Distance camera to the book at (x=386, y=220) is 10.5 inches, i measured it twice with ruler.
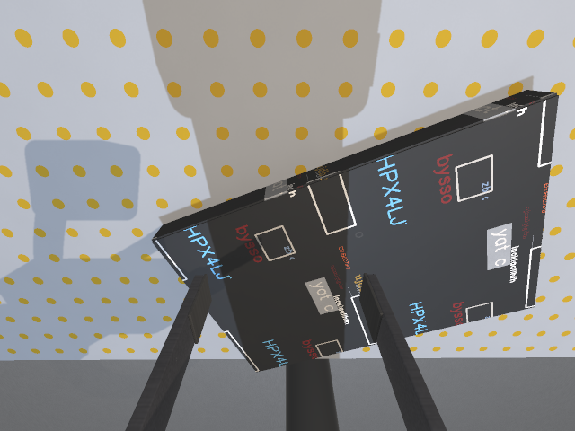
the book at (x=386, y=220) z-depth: 10.5 inches.
